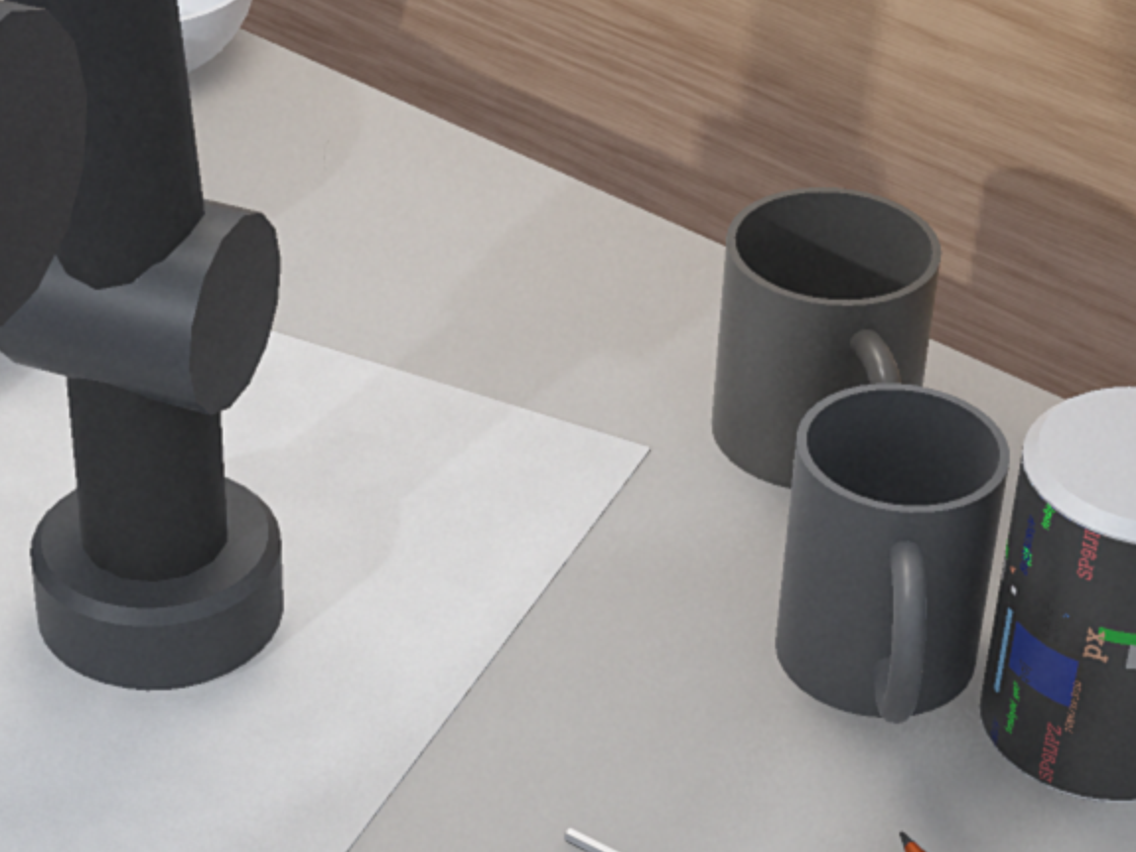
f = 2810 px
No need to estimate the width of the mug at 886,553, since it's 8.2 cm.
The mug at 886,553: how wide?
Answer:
8.2 cm
